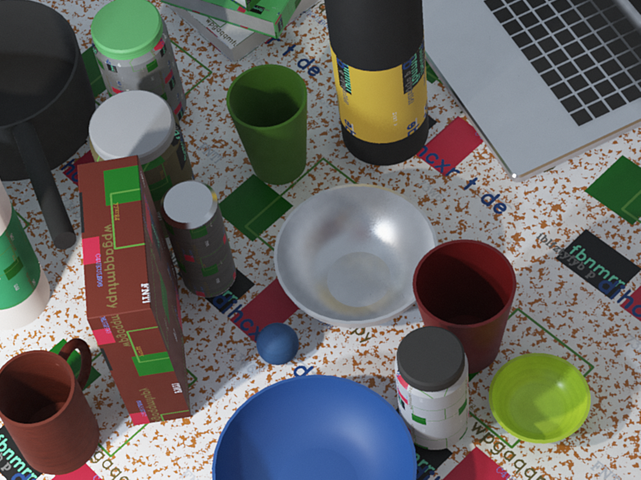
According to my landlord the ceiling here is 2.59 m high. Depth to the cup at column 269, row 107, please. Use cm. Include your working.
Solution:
True size ≈ 12.3 cm
Edges: (266, 64), (266, 183)
Apparent size = 183 − 64 = 119 px
Focal length ≈ 1550 px
Distance from the camera = focal length × true size ÷ apparent size = 1550 × 12.3 ÷ 119 = 160.2 cm
